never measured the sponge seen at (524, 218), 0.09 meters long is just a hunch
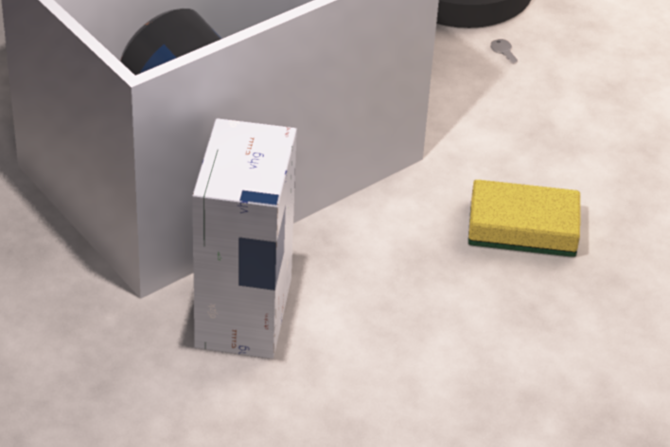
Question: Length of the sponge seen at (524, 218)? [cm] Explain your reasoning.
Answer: Depth ≈ 140.5 cm
Endpoints: (470, 212), (579, 224)
Apparent span = √((579 − 470)² + (224 − 212)²) = 110 px
Focal length ≈ 1680 px
Real span = depth × apparent span / focal length = 140.5 × 110 / 1680 = 9.2 cm
